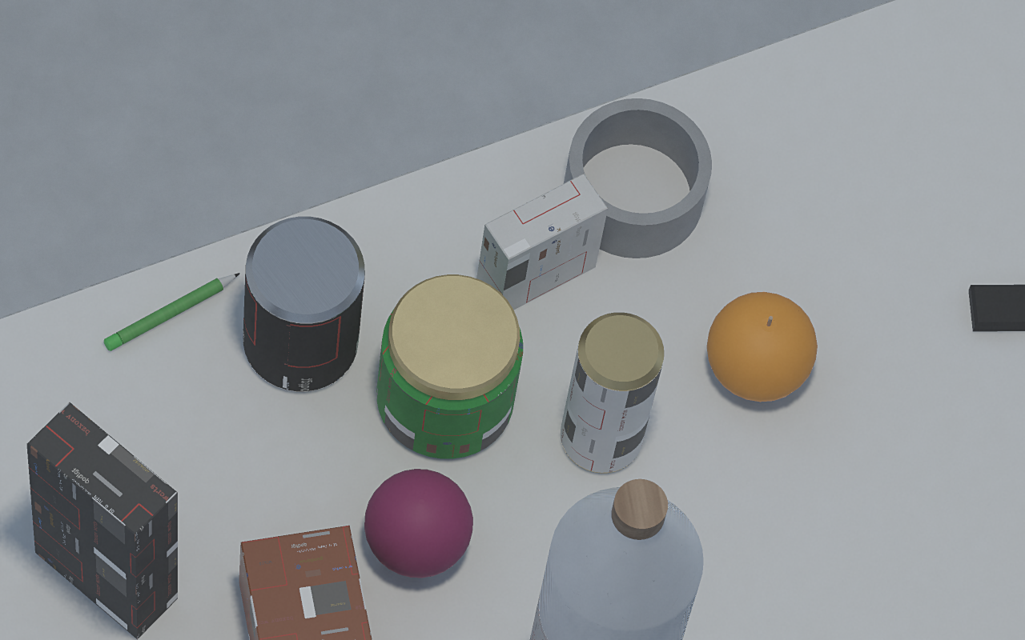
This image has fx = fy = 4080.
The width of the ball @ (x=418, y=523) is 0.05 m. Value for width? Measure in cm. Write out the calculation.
Real size = 5.0 cm (from the question)
No estimate is needed, so the answer is 5.0 cm.
